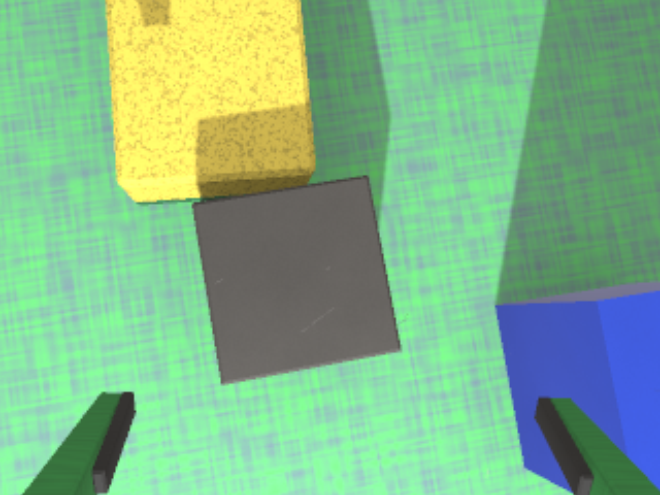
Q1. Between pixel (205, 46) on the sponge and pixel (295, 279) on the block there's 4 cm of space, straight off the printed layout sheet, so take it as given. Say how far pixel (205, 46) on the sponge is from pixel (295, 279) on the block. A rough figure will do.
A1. The answer is 4 cm.

